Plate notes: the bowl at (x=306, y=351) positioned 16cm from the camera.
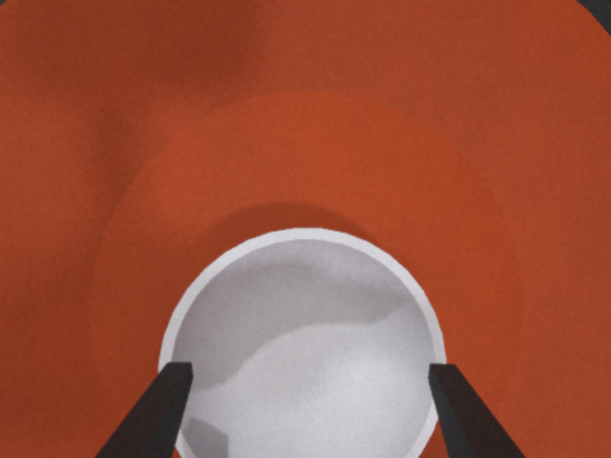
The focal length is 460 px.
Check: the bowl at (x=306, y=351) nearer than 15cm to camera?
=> nope
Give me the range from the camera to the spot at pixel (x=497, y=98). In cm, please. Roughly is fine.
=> 17
